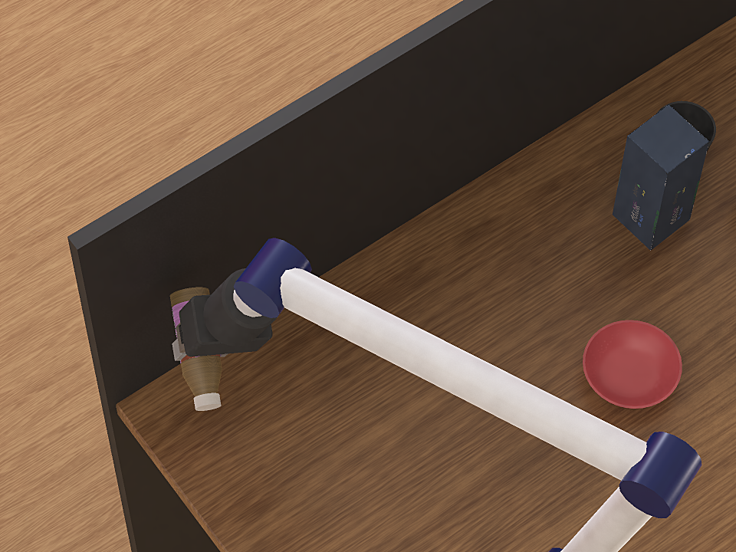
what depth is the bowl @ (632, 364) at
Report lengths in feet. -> 10
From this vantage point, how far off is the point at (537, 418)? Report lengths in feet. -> 8
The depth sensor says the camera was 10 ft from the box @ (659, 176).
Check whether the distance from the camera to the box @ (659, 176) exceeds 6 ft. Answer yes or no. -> yes
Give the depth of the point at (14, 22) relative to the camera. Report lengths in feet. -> 15
